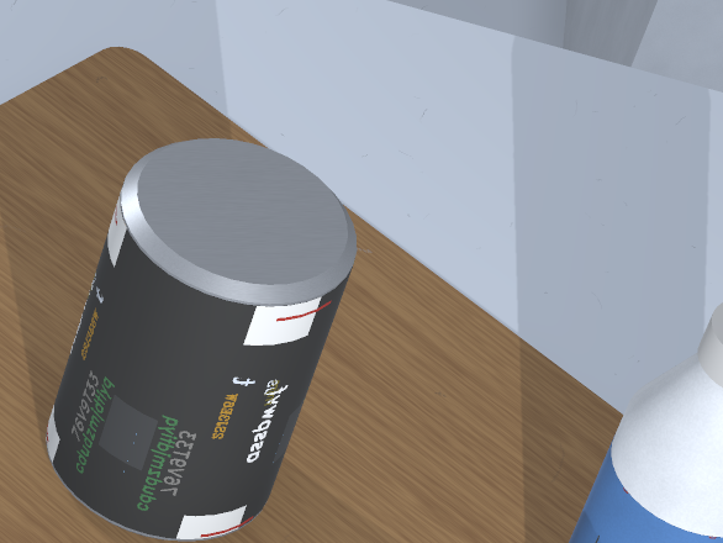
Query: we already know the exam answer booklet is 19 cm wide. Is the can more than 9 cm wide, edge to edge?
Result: no
